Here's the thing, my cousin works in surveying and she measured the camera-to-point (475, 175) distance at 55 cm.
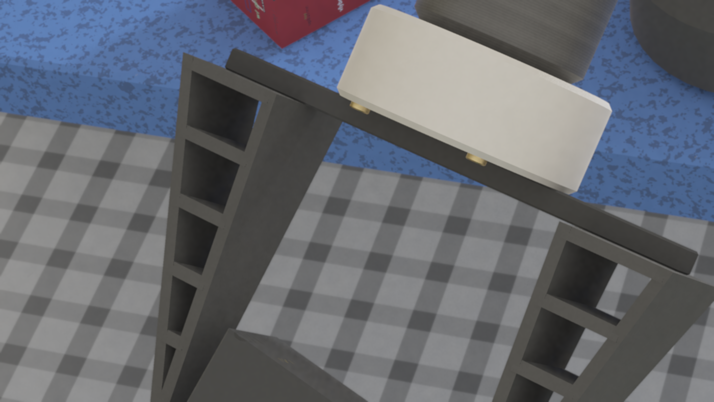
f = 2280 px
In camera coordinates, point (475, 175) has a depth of 55 cm.
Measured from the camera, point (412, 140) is 55.9 cm away.
